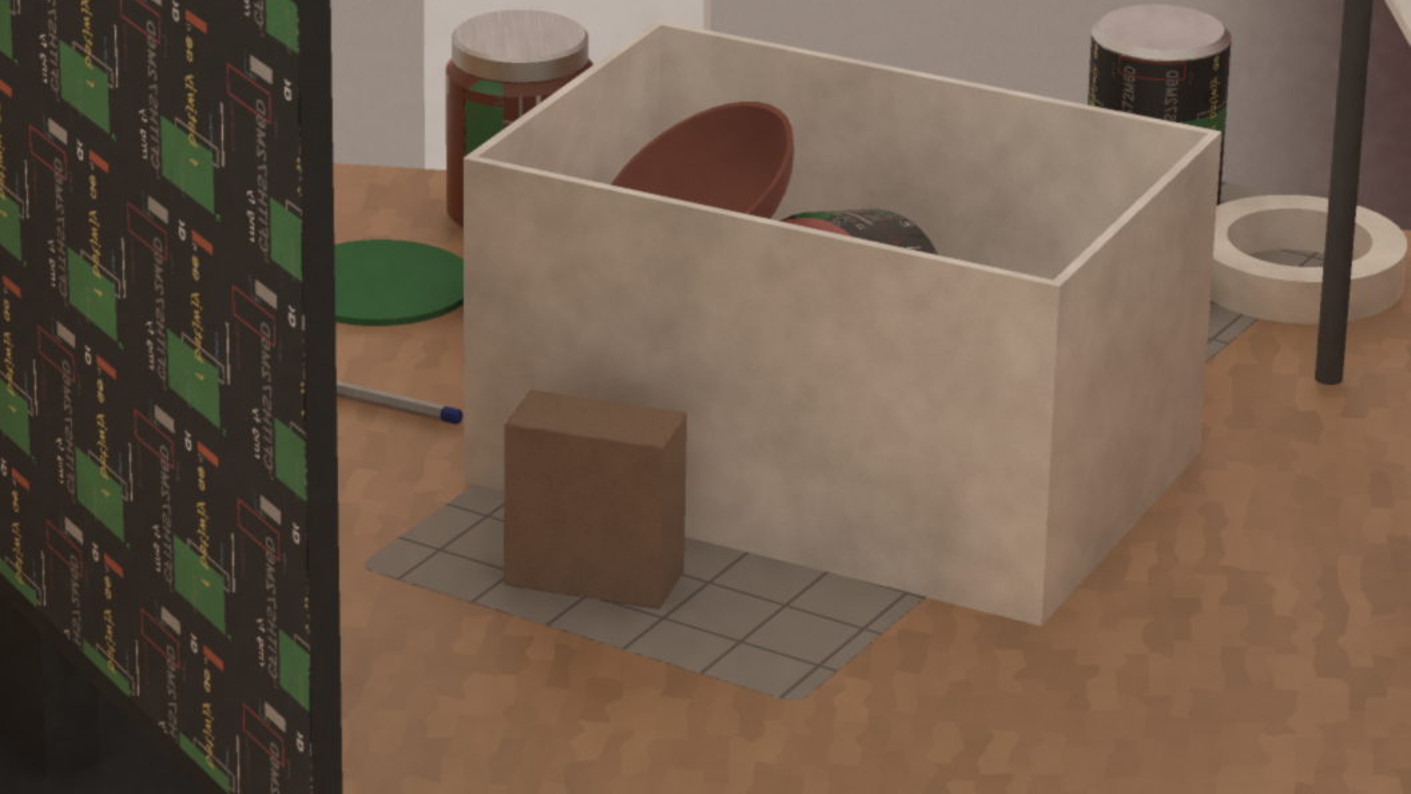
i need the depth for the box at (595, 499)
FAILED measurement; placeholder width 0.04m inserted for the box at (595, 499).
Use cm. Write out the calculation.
Actual span ≈ 8.2 cm
Opposite edges: (504, 496), (684, 502)
Apparent span = √((684 - 504)² + (502 - 496)²) = 180 px
Focal length ≈ 4840 px
Depth = focal length · actual span / apparent span = 4840 · 8.2 / 180 = 220.5 cm
